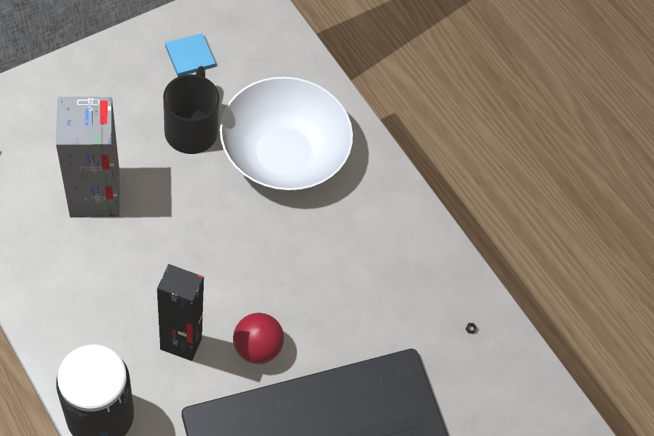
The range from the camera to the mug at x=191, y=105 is 165 centimeters.
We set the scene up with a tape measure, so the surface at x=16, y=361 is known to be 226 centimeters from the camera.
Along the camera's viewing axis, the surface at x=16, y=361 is 226 centimeters out.
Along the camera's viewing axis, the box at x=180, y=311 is 135 centimeters out.
